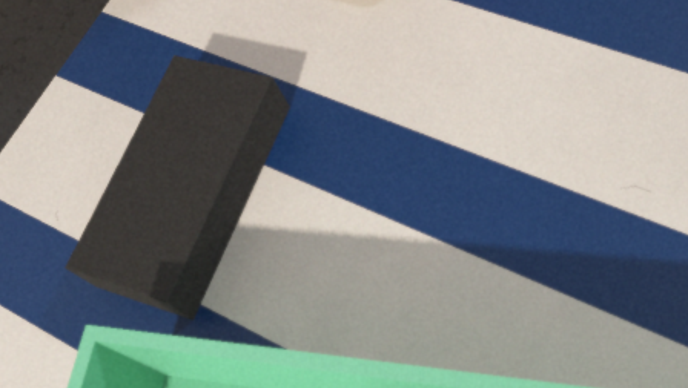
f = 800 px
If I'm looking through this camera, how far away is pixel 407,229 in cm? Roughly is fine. ~17cm
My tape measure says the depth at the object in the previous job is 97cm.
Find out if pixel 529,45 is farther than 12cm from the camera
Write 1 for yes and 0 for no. 1
